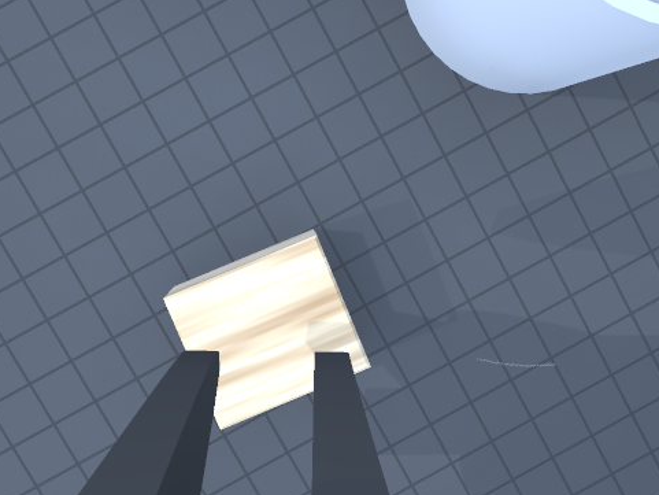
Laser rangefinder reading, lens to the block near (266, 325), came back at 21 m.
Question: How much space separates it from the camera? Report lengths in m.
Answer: 21 m can't be right. It looks like about 0.159 m.

